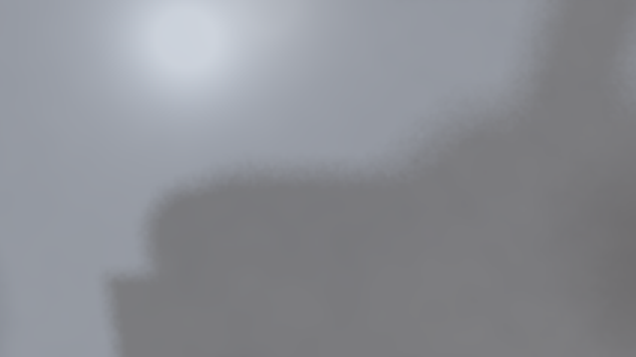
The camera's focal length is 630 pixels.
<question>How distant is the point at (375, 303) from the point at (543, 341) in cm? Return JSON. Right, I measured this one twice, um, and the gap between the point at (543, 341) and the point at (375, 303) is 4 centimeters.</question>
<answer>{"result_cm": 4}</answer>
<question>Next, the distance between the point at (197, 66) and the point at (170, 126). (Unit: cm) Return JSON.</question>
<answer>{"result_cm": 1.3}</answer>
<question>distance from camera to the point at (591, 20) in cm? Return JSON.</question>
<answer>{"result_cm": 11.8}</answer>
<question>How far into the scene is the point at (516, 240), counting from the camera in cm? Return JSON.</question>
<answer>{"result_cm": 13.2}</answer>
